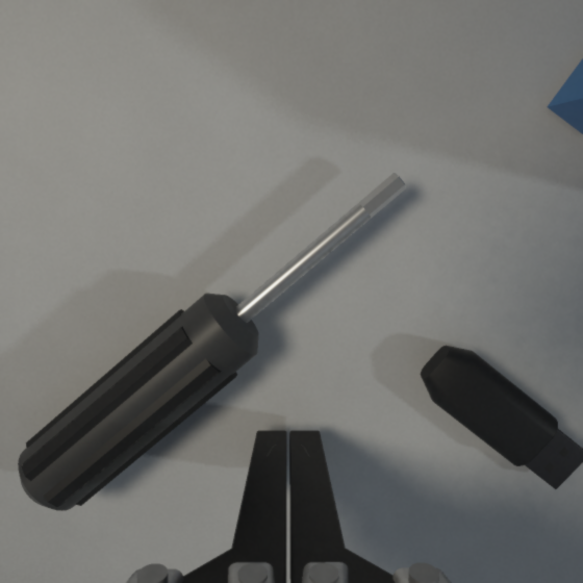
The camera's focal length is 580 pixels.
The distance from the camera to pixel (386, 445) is 15 centimeters.
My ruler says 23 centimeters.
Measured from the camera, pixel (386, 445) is 23 centimeters away.
